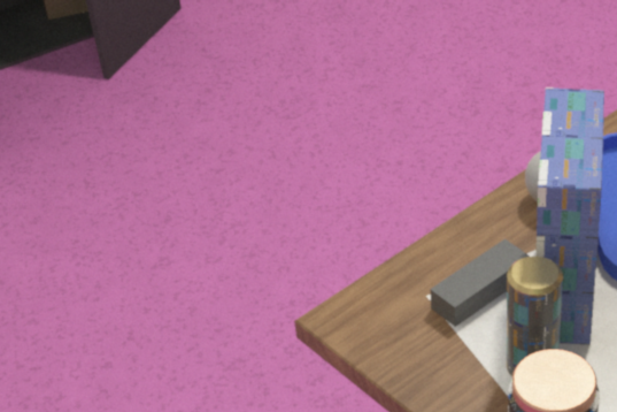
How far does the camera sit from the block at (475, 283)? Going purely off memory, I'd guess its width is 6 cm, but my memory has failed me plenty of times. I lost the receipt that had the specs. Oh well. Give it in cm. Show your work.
Physical size ≈ 4.7 cm
Edge pixels: (467, 263), (492, 301)
Size in pixels = √((492 − 467)² + (301 − 263)²) = 45 px
Focal length ≈ 1460 px
Depth = focal length × physical size / size in pixels = 1460 × 4.7 / 45 = 152.5 cm
